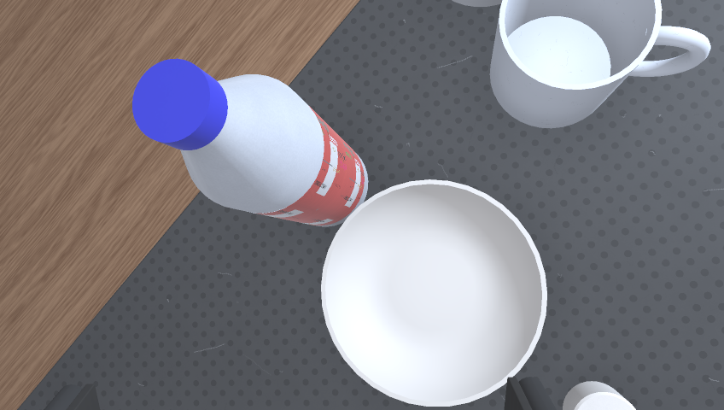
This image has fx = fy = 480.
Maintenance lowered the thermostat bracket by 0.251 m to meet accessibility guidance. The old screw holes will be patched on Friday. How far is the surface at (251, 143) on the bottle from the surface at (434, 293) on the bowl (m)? roughly 0.191 m
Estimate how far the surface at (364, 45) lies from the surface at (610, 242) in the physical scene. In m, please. roughly 0.225 m
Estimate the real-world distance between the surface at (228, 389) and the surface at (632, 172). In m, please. roughly 0.328 m
